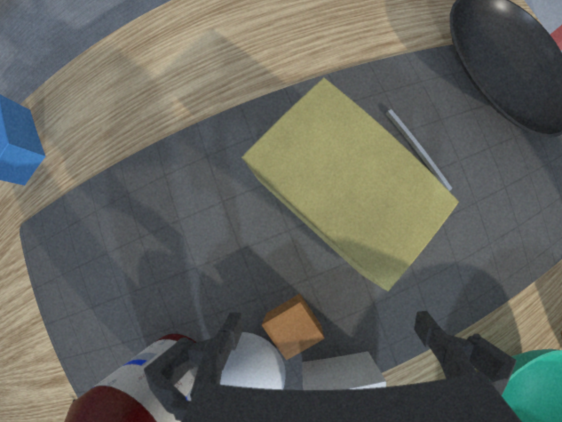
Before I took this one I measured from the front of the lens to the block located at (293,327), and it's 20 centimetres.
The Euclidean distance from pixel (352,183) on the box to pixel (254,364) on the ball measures 13.3 centimetres.
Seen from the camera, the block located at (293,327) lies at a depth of 20 centimetres.
